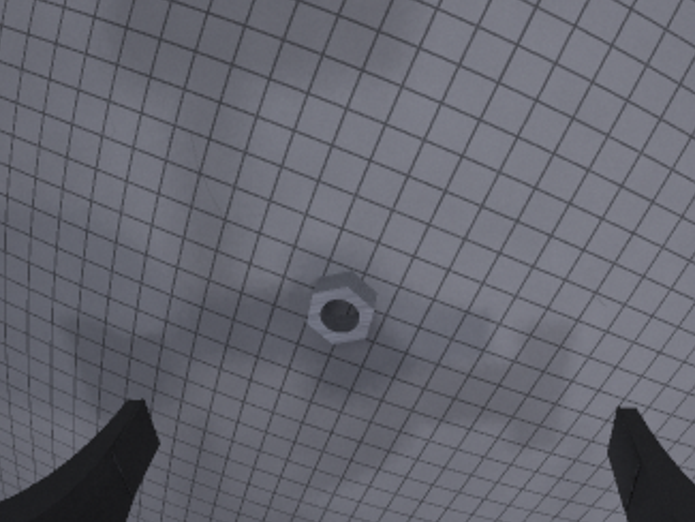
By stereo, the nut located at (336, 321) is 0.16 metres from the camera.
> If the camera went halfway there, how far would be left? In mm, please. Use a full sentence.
That would be 80 mm.
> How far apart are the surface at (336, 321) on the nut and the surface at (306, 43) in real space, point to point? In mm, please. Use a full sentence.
The distance from the surface at (336, 321) on the nut to the surface at (306, 43) is 71 mm.
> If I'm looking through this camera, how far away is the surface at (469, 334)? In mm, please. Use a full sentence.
The surface at (469, 334) has a depth from the camera of 161 mm.
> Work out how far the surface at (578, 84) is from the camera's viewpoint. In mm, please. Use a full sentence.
Seen from the camera, the surface at (578, 84) lies at a depth of 126 mm.
